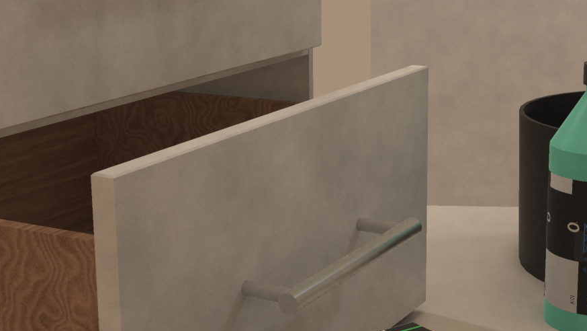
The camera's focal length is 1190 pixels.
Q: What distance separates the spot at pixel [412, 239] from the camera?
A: Maybe 770 mm.
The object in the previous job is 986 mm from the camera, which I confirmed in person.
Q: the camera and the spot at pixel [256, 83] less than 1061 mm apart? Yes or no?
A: Yes.
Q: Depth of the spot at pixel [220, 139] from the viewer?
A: It's 558 mm away.
